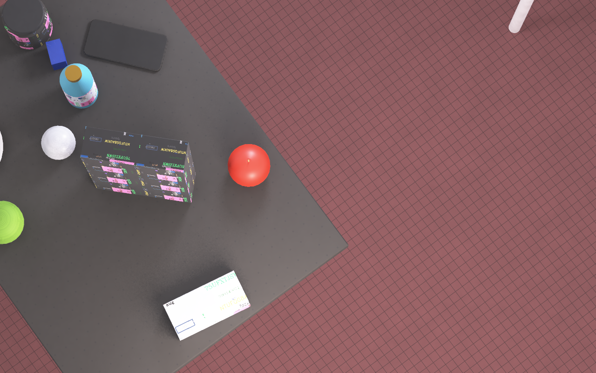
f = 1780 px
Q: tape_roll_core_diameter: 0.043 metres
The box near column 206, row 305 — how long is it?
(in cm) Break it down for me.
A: Distance from the camera ≈ 331.4 cm
Edge pixels: (172, 322), (242, 288)
Apparent size = √((242 - 172)² + (322 - 288)²) = 78 px
Physical size = distance from the camera · apparent size / focal length = 331.4 · 78 / 1780 = 14.5 cm
